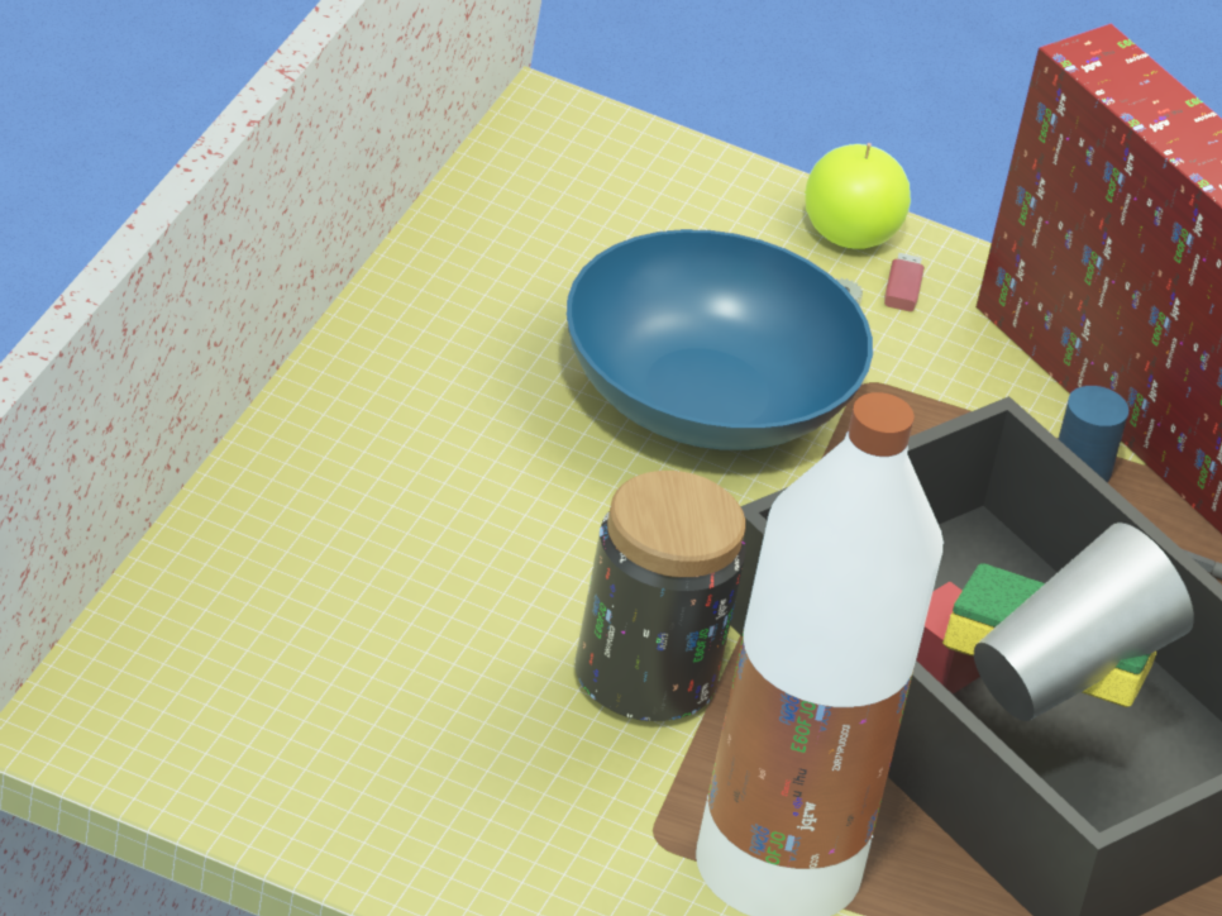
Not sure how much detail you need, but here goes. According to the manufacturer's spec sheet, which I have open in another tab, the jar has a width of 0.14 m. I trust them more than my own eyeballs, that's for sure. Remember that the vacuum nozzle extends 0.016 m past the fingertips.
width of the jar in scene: 0.14 m
